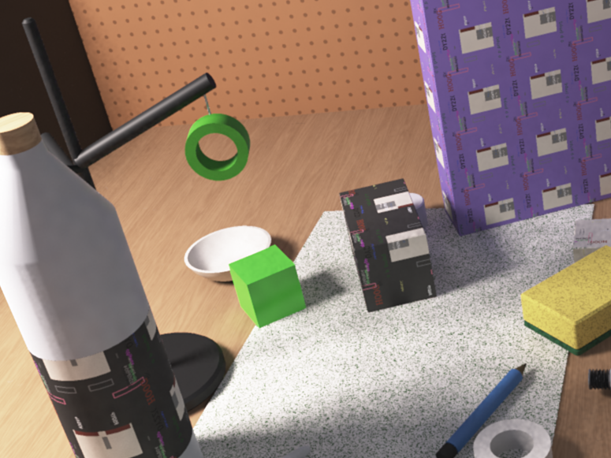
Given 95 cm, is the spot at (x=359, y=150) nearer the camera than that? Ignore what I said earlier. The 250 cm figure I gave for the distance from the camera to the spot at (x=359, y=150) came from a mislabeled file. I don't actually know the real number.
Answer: no
